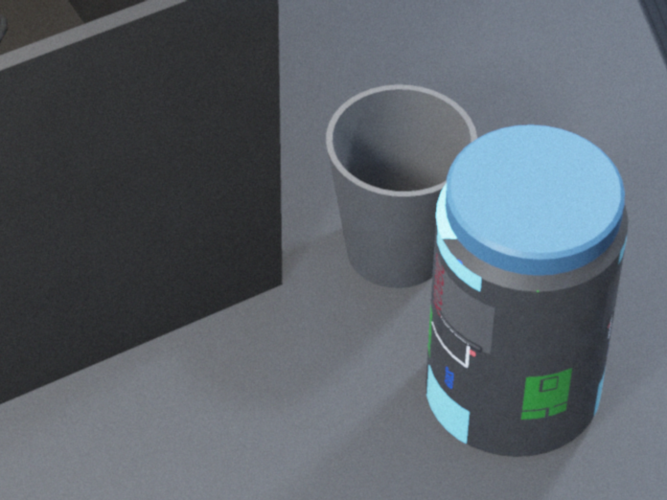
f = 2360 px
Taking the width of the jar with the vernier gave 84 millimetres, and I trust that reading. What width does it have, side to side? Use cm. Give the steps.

Actual size = 8.4 cm (as stated)
Answer: 8.4 cm
